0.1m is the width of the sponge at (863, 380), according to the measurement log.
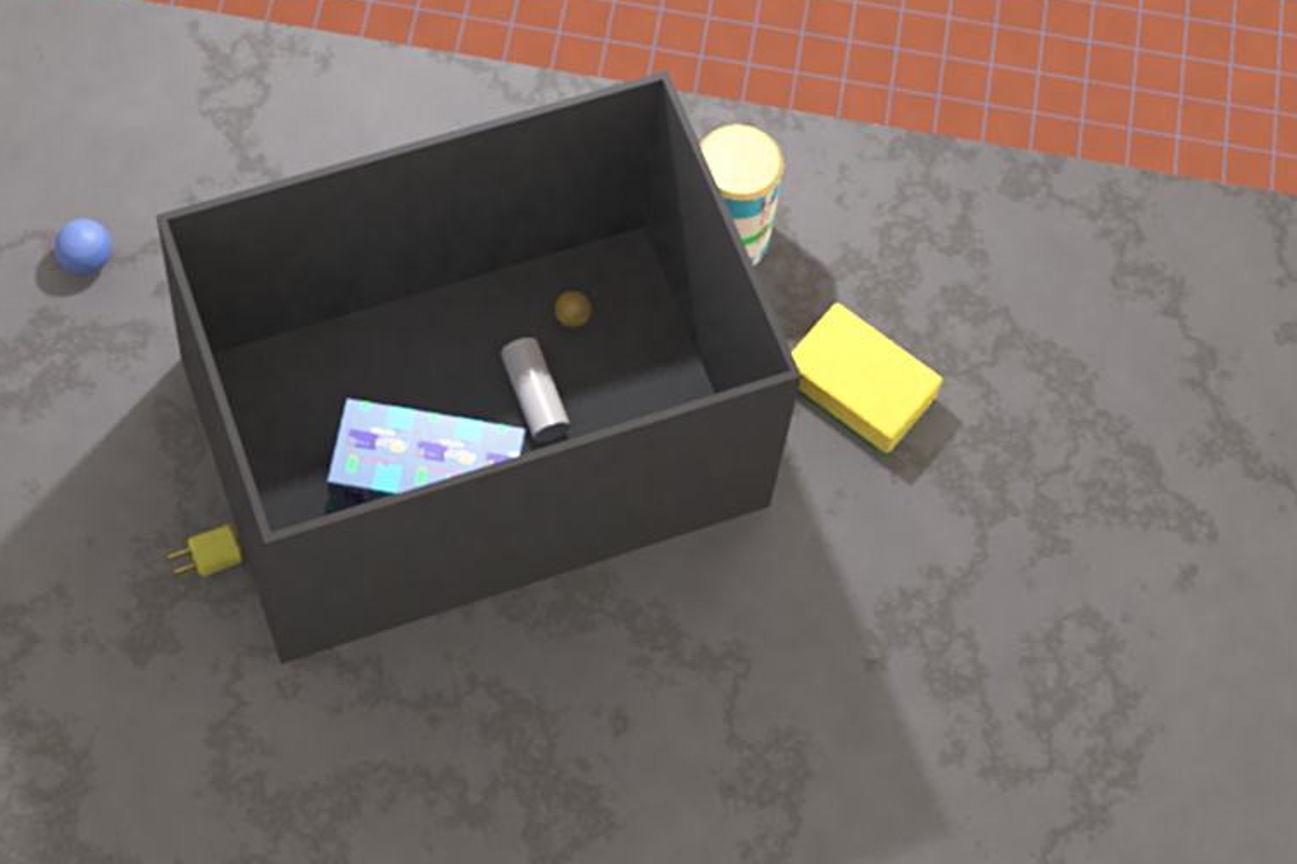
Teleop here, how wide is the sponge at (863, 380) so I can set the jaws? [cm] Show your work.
Real size = 10.0 cm, as given
No estimate is needed, so the answer is 10.0 cm.
